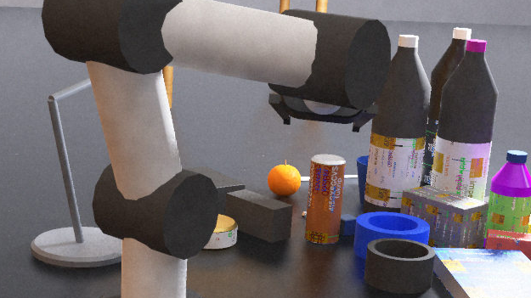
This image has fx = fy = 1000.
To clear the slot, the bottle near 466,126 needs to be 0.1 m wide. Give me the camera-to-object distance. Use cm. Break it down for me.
Actual span ≈ 8.6 cm
Edges: (439, 114), (494, 122)
Apparent span = √((494 - 439)² + (122 - 114)²) = 56 px
Distance = focal length × actual span / apparent span = 1000 × 8.6 / 56 = 153.6 cm
